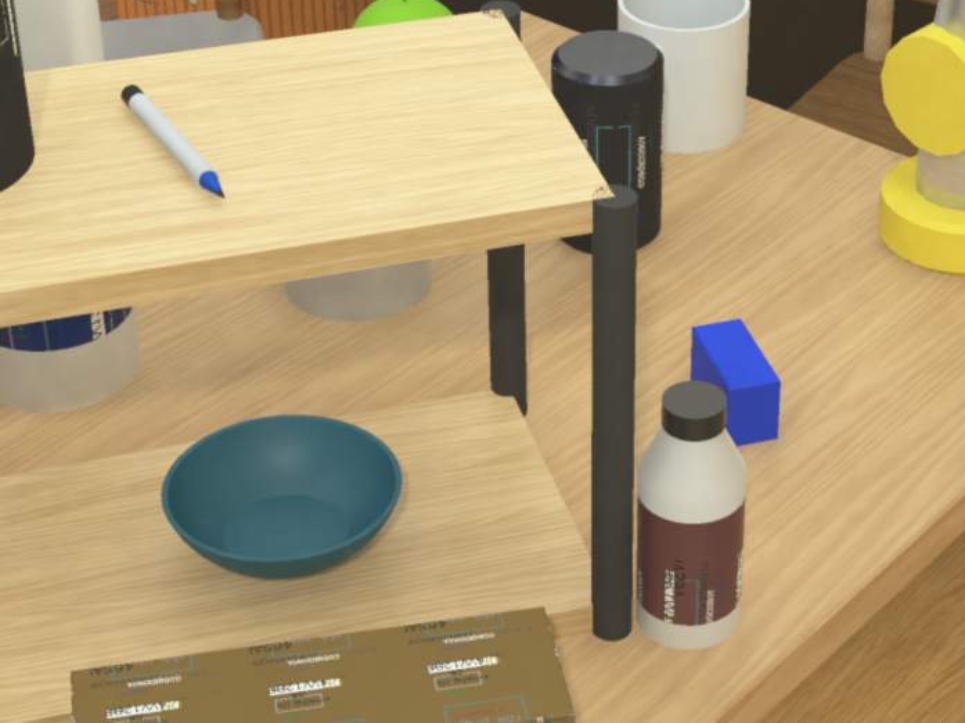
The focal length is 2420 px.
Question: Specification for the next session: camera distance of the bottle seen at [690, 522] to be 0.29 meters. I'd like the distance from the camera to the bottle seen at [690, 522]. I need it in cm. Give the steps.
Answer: Actual size ≈ 5.0 cm
Edge pixels: (637, 514), (743, 516)
Size in the image = √((743 − 637)² + (516 − 514)²) = 106 px
Depth = focal length × actual size ÷ size in the image = 2420 × 5.0 ÷ 106 = 114.2 cm
